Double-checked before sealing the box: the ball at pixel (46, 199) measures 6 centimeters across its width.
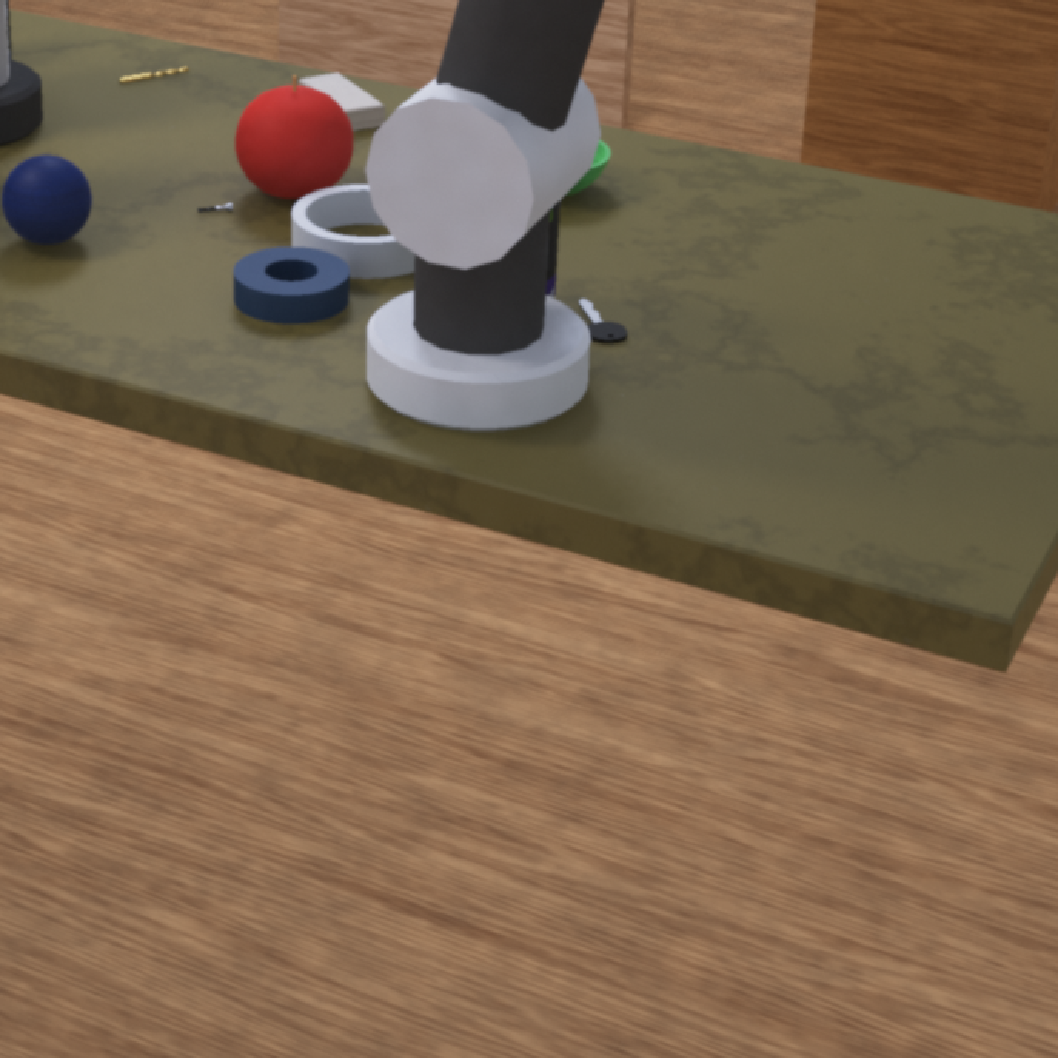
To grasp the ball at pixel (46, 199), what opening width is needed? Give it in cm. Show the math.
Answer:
Real size ≈ 6.0 cm (your figure)
So the width is 6.0 cm.
